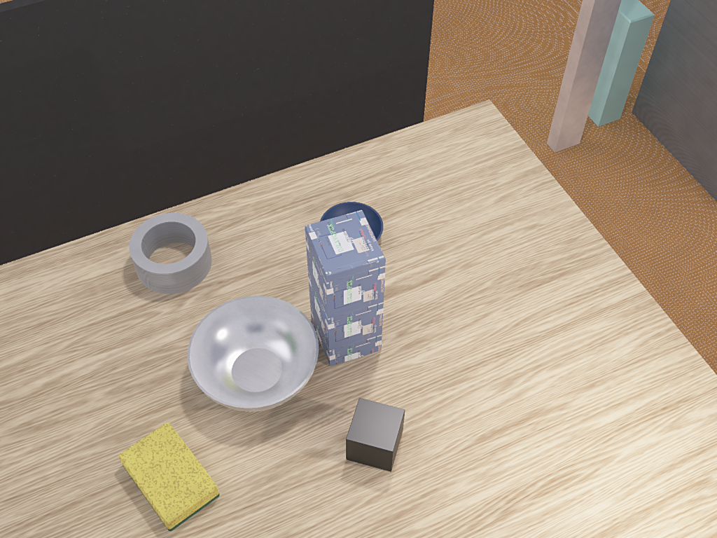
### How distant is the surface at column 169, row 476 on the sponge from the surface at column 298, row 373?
~8 inches.

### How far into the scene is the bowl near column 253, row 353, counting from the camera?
~46 inches.

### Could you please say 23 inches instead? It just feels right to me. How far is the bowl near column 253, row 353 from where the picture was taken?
~46 inches.

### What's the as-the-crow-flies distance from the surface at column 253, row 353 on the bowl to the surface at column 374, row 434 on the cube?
~9 inches.

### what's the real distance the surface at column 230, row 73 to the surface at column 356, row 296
~24 inches.

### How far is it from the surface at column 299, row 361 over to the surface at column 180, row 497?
~9 inches.

